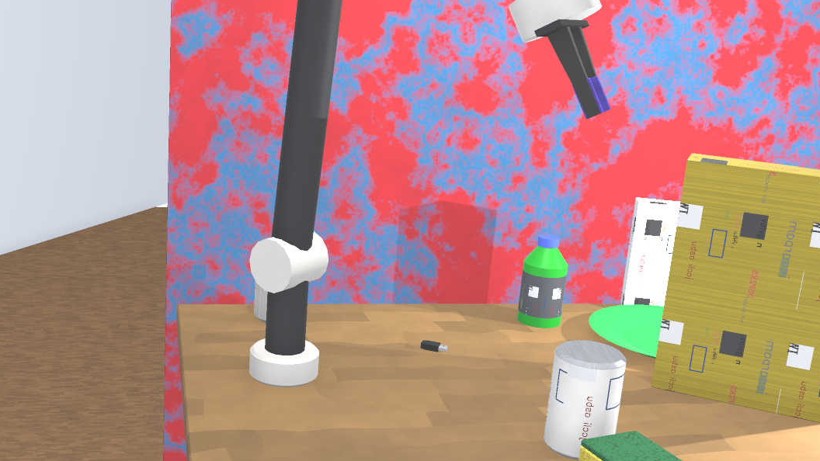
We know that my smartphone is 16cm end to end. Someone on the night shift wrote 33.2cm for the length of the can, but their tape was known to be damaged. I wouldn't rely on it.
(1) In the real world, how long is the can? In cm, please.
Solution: 12.4
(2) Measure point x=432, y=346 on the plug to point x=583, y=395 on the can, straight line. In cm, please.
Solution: 32.3
